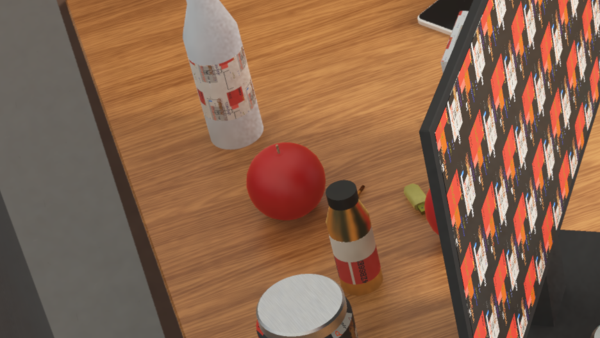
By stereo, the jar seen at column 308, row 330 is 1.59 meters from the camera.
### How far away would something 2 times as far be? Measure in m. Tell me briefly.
Going by the figure you gave, it's 3.18 meters.

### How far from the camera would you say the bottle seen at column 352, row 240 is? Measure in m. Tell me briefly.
It's 1.7 meters away.

